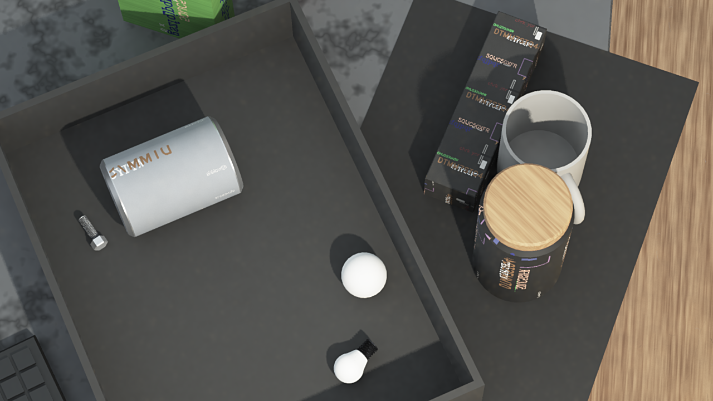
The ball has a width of 0.04 m.
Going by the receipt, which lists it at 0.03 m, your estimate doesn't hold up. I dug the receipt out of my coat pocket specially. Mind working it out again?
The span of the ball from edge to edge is 0.03 m.
